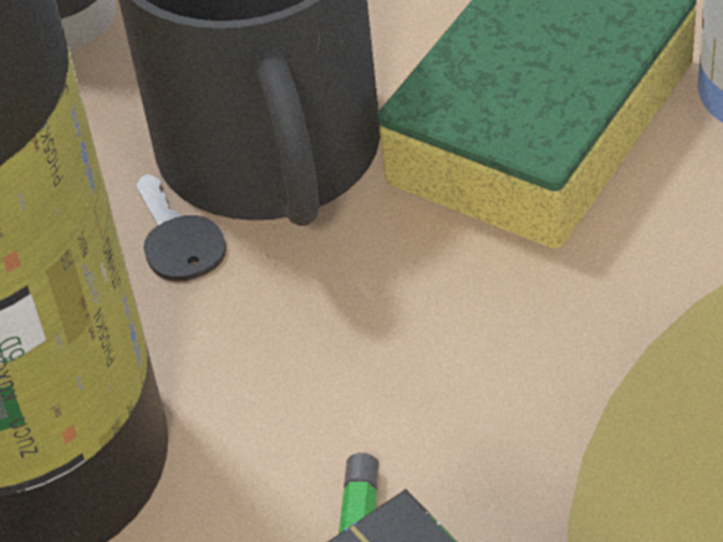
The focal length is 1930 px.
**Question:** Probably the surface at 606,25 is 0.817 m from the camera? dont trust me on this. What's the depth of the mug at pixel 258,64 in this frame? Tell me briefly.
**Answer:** Looks like 0.593 m.

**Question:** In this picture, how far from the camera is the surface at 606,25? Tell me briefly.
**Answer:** Maybe 0.651 m.

